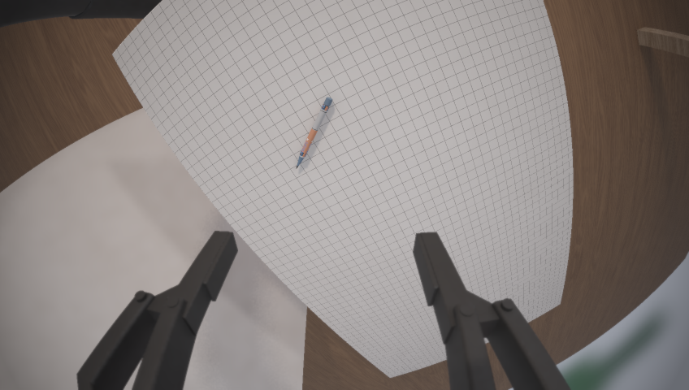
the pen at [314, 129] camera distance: 321 mm
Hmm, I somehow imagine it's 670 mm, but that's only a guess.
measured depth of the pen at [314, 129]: 321 mm
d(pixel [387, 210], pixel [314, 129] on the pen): 156 mm
